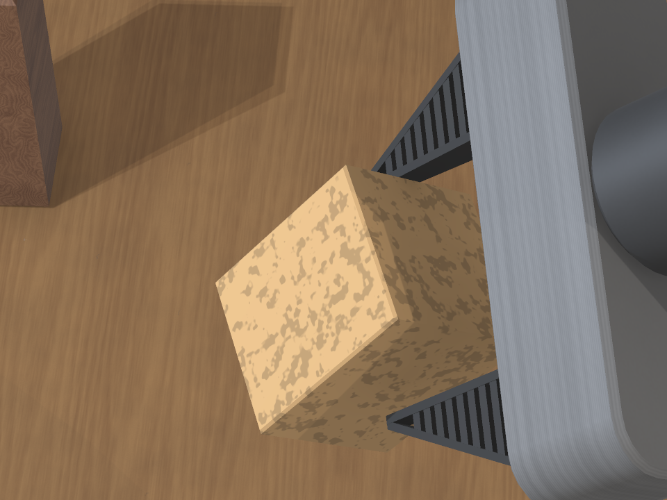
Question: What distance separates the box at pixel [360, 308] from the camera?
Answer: 30 inches

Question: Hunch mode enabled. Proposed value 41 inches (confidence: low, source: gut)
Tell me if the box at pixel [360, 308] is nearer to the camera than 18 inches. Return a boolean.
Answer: False

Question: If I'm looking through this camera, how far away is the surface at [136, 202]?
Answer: 79 inches

